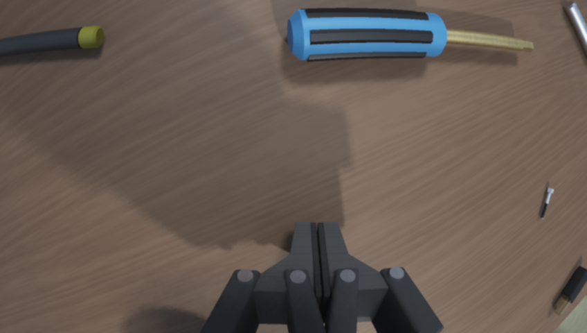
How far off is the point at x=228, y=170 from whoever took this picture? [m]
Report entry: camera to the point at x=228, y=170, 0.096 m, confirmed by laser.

0.096 m.

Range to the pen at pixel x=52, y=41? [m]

0.072 m.

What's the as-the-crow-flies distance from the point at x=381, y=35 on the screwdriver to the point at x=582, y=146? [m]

0.167 m.

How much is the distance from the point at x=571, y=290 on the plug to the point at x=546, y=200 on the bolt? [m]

0.098 m.

